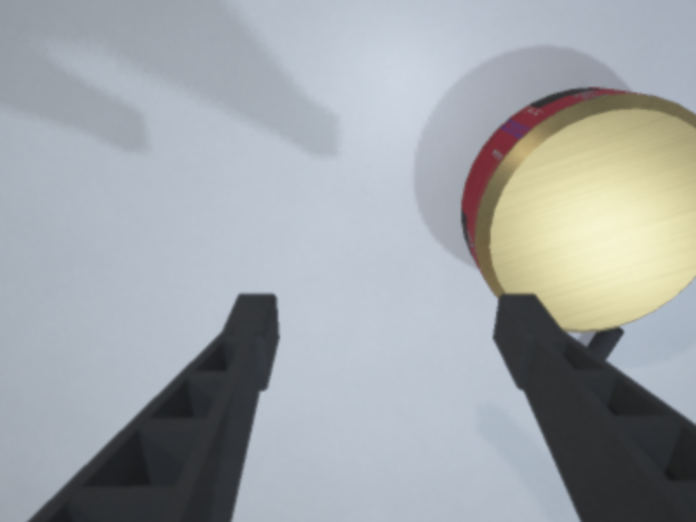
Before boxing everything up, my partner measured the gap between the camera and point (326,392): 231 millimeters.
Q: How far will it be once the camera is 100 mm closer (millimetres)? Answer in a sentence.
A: That would be 131 mm.
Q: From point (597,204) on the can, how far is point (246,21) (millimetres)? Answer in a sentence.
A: Going straight from point (597,204) on the can to point (246,21) covers 133 mm.
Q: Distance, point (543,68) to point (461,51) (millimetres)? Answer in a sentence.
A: Measured point to point, point (543,68) and point (461,51) are 30 mm apart.
